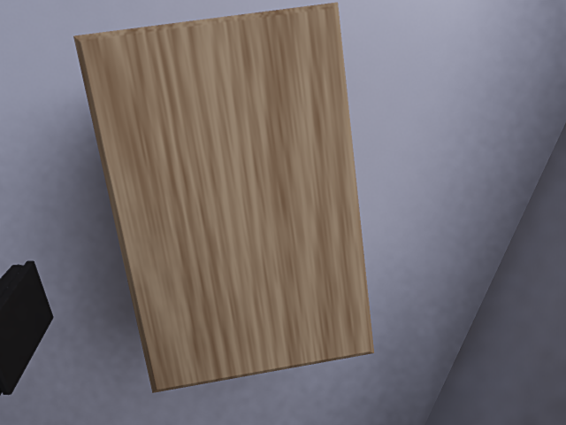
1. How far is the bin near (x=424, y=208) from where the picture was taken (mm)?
roughly 159 mm
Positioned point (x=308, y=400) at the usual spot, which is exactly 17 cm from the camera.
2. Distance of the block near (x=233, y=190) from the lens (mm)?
roughly 88 mm
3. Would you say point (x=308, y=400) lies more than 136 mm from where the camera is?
yes
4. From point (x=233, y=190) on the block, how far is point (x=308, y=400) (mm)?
roughly 109 mm
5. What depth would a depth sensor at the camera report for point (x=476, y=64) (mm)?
roughly 151 mm
